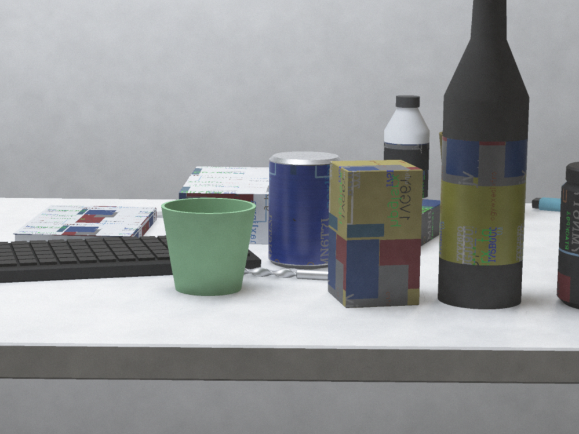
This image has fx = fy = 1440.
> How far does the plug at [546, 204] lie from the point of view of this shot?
about 1.79 m
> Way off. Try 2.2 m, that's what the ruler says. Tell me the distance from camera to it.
2.2 m
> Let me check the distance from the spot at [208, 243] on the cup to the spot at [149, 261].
about 0.14 m
